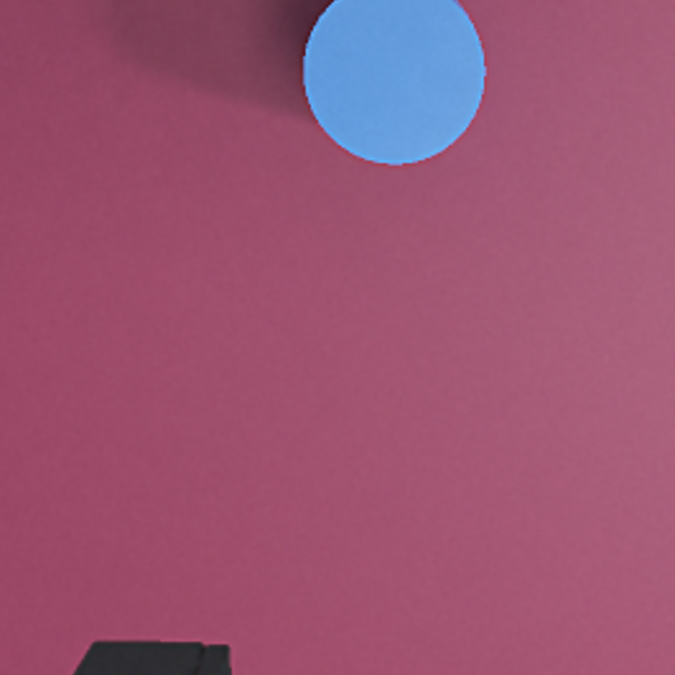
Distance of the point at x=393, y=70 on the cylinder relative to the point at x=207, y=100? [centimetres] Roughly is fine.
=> 5
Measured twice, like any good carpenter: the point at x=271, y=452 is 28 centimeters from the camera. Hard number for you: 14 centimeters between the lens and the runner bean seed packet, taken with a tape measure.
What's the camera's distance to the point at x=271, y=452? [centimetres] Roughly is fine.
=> 28
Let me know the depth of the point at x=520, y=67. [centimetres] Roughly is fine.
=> 25
